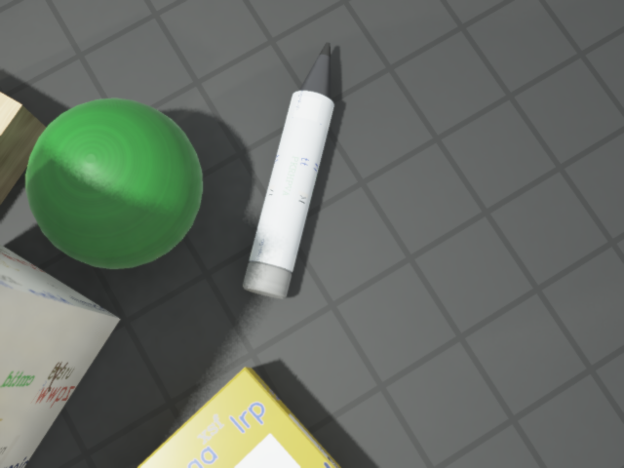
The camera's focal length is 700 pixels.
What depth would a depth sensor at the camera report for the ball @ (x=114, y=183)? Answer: 24.3 centimetres
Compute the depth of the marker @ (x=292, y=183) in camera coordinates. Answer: 29.1 centimetres
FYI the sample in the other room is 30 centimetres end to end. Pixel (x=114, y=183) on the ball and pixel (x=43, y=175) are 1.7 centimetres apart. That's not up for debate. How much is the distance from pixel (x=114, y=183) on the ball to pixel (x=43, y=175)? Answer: 1.7 centimetres
